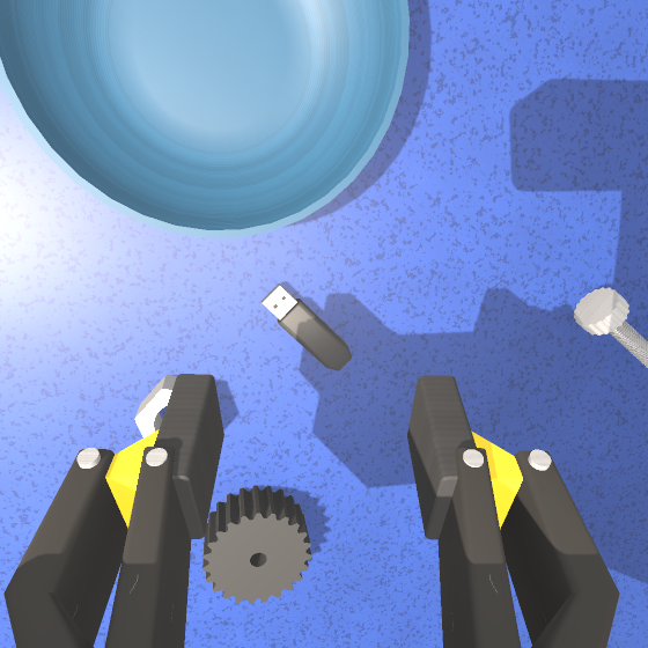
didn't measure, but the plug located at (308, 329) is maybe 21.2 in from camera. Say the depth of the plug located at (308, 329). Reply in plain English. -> Somewhere near 8.8 in.
